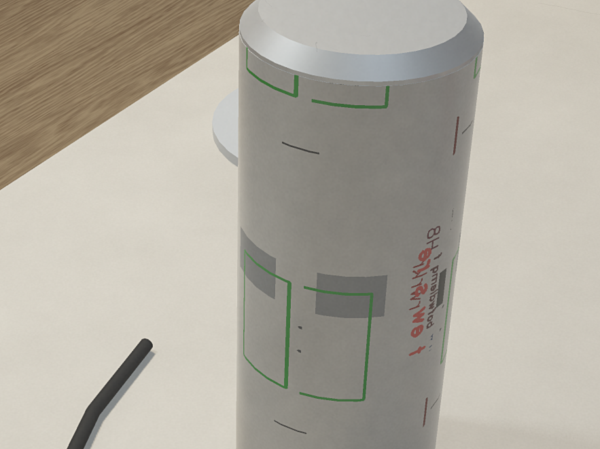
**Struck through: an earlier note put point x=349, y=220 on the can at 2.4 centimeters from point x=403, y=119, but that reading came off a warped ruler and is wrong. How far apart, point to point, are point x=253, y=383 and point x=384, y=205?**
My estimate is 6.6 centimeters.

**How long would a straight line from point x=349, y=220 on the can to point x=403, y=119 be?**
Close to 2.6 centimeters.

